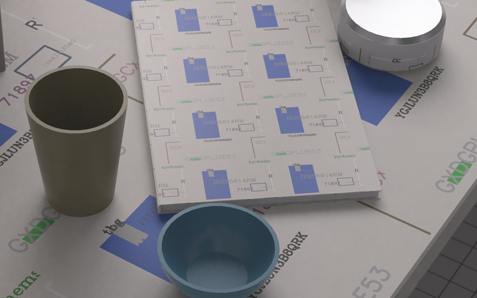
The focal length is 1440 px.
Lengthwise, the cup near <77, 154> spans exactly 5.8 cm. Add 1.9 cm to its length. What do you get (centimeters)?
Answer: 7.7 cm
